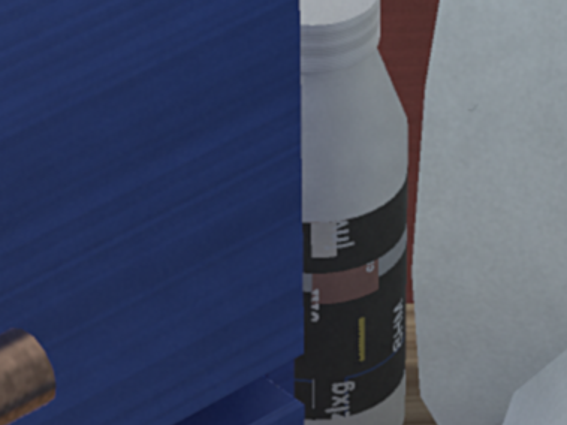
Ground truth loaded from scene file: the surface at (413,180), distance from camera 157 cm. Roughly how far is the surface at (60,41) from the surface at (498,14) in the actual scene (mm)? 118
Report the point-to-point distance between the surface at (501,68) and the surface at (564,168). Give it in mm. 15
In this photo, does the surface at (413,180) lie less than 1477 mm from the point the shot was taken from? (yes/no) no
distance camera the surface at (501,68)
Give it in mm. 514
